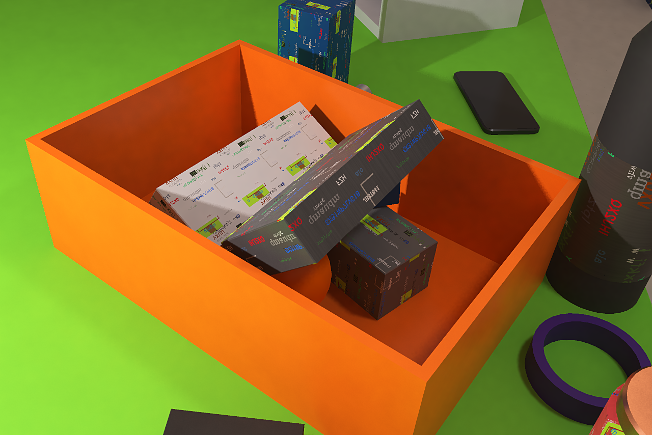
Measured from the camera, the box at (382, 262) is 22 inches away.
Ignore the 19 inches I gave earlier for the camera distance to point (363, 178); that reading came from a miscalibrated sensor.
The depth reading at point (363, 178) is 18 inches.
